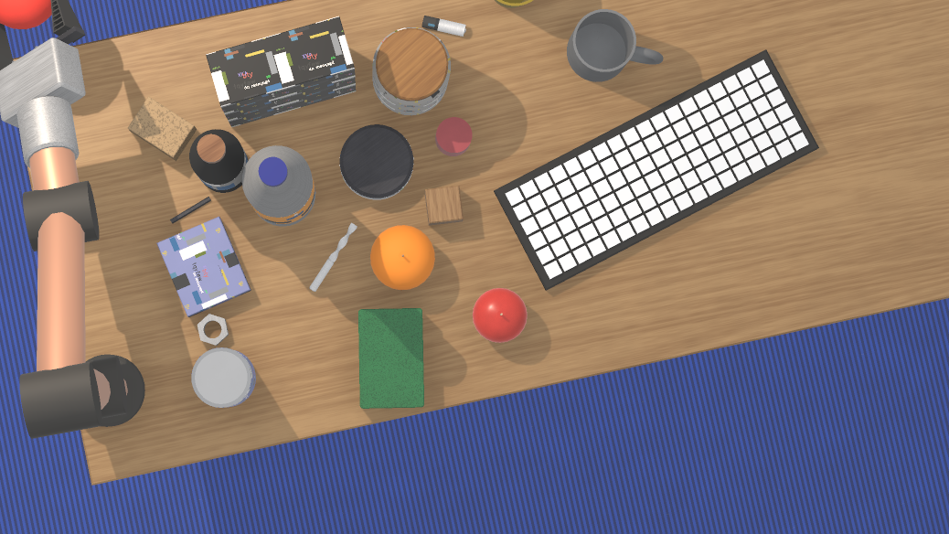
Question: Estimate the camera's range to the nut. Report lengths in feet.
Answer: 9.5

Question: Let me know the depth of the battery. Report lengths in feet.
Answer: 9.7

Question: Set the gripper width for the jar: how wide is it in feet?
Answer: 0.3

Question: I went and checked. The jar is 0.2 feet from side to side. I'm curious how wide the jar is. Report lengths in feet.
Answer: 0.2

